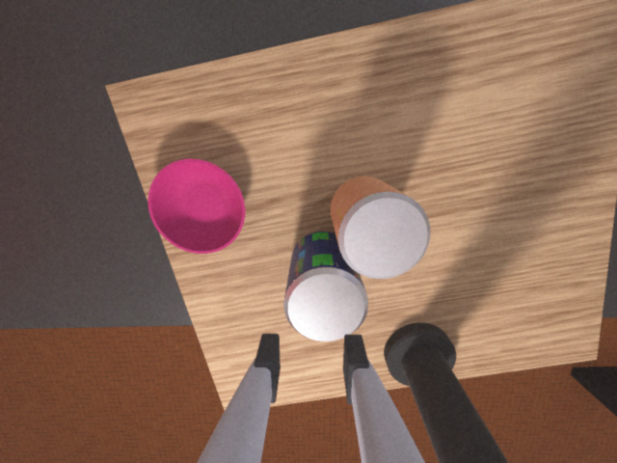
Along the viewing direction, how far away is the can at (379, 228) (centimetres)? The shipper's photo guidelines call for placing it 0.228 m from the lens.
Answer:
About 22.7 centimeters
